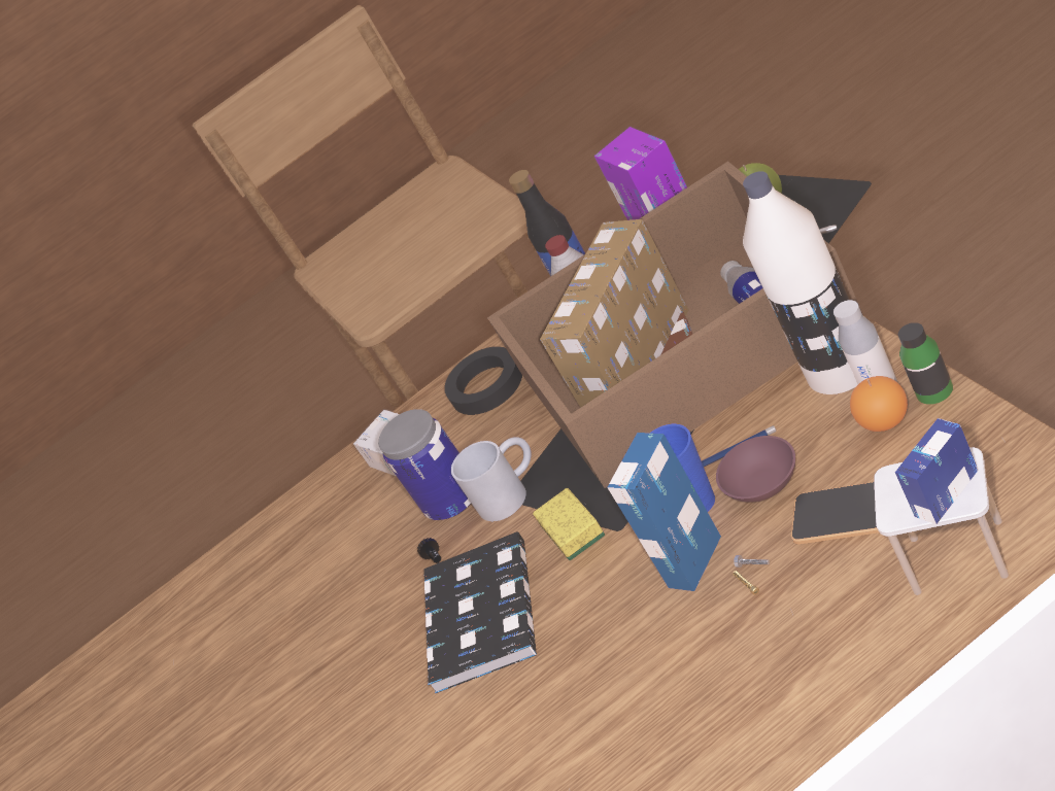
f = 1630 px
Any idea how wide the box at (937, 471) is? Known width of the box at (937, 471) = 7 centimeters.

7 centimeters

